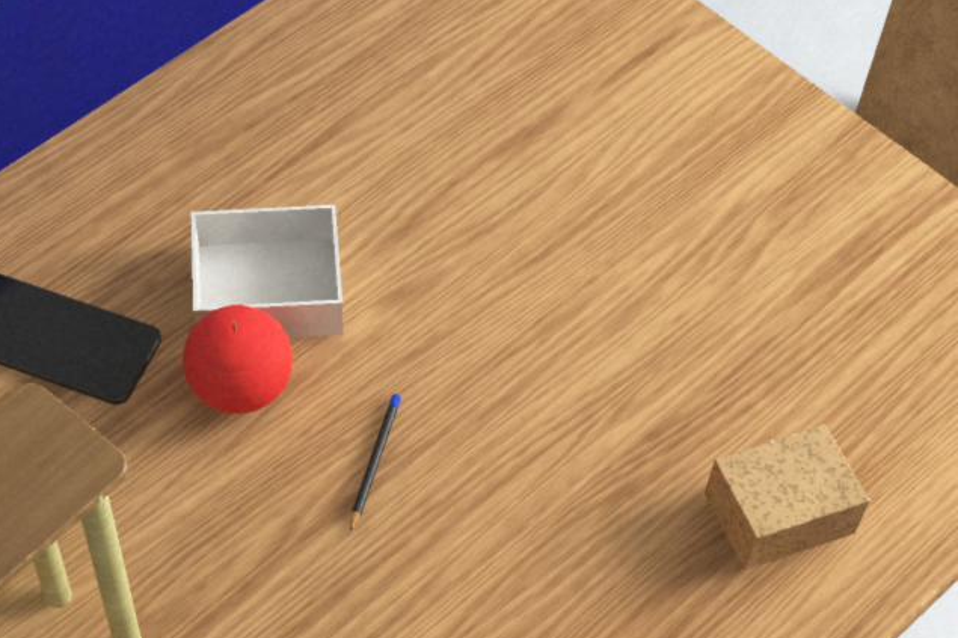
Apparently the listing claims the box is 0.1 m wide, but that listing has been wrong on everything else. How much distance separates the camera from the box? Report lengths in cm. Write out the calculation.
Real size ≈ 9.8 cm
Endpoints: (718, 518), (852, 474)
Apparent size = √((852 - 718)² + (518 - 474)²) = 141 px
Focal length ≈ 1890 px
Depth = focal length × real size / apparent size = 1890 × 9.8 / 141 = 131.4 cm
